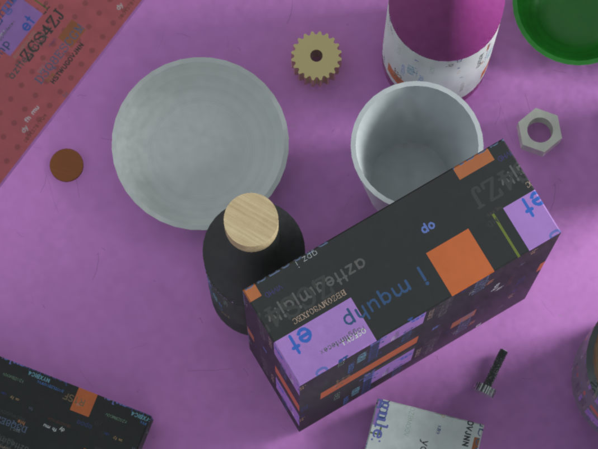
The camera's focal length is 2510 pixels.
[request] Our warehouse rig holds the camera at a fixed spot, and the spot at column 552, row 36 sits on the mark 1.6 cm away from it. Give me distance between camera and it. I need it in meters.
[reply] 1.6 cm can't be right. It looks like about 1.63 meters.
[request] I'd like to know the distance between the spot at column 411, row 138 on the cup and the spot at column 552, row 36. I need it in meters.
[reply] 0.12 meters
